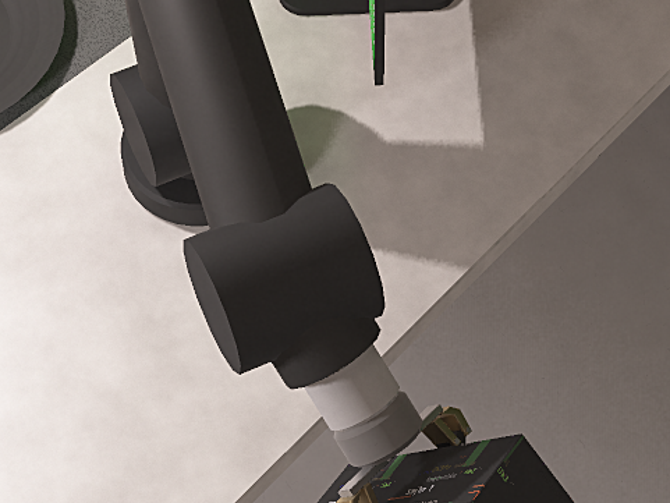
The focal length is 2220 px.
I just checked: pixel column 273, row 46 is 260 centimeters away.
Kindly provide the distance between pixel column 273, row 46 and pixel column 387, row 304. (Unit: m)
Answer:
0.37 m
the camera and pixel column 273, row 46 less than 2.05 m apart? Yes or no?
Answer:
No
